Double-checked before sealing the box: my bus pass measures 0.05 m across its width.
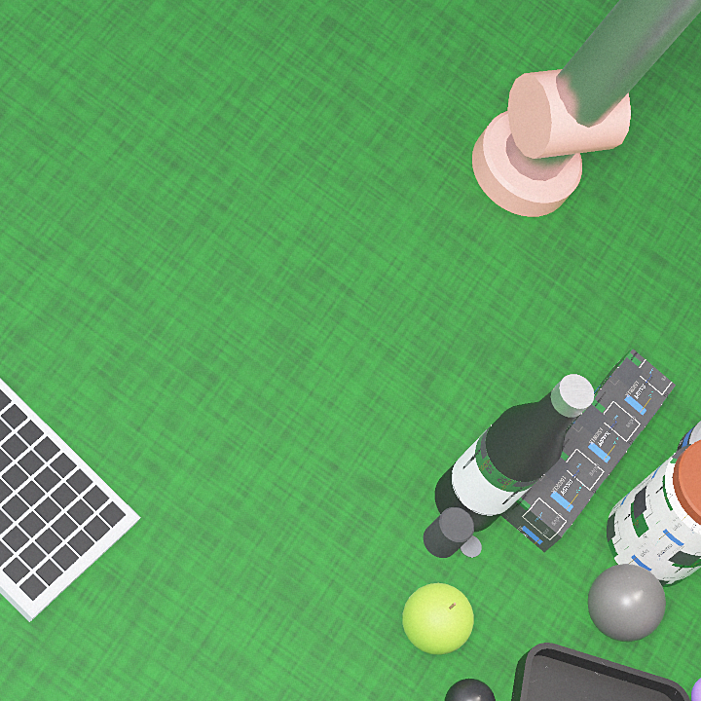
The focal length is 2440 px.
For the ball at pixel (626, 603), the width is 0.07 m.
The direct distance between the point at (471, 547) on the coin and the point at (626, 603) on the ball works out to 0.14 m.
